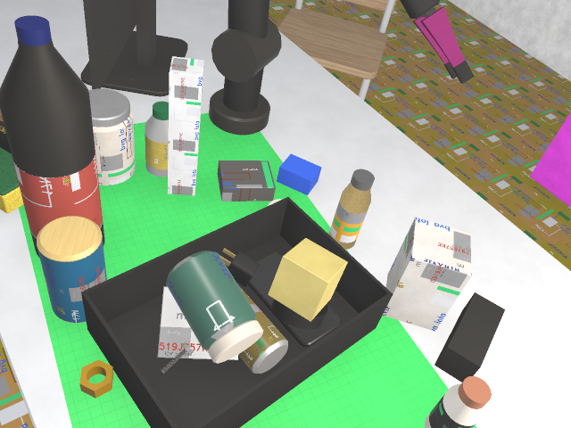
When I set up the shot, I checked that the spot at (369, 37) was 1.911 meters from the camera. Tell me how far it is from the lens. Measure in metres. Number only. 1.911
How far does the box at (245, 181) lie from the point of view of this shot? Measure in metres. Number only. 0.702
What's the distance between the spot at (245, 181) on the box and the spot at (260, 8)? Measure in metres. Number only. 0.23
